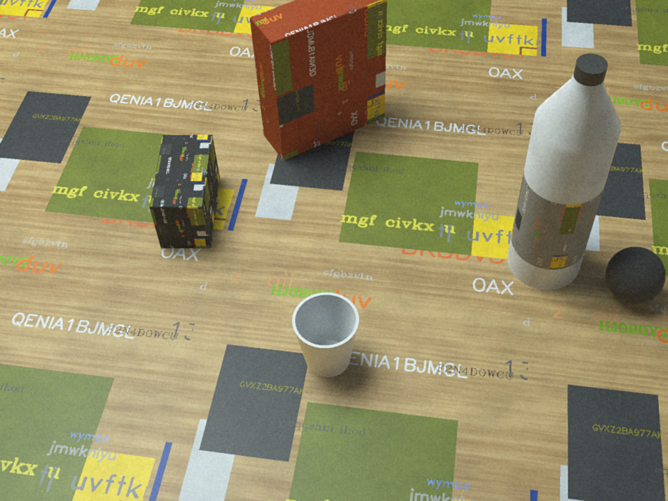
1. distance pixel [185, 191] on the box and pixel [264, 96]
182 mm
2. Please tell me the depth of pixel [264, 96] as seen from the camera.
1204 mm
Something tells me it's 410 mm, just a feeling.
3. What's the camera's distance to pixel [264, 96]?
1204 mm
